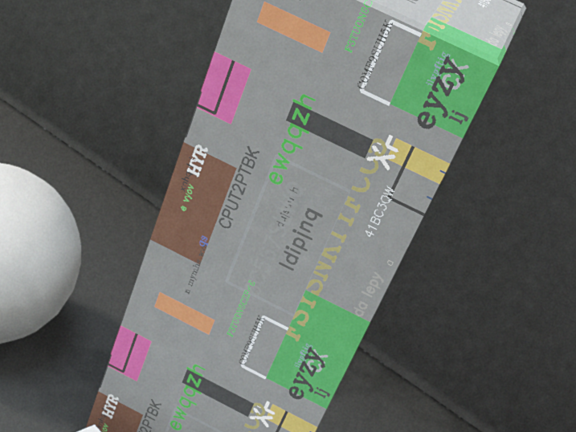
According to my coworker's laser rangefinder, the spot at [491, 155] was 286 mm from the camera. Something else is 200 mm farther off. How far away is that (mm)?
486
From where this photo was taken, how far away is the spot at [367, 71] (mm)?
178
